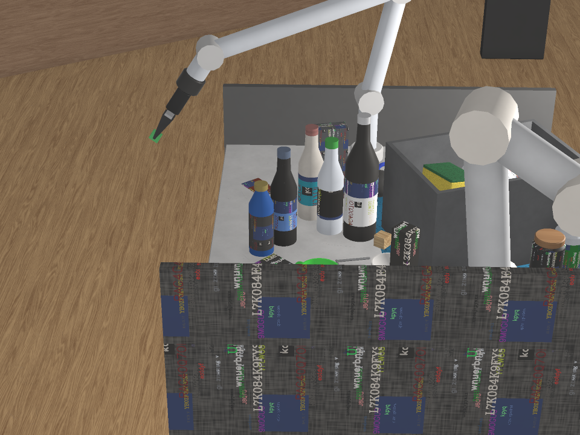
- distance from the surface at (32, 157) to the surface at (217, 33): 1.7 m.
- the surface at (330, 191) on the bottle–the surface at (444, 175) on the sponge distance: 0.3 m.
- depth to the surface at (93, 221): 4.3 m.
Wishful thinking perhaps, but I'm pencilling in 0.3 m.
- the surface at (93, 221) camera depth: 4.3 m.
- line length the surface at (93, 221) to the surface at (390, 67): 2 m.
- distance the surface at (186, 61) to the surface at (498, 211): 3.8 m.
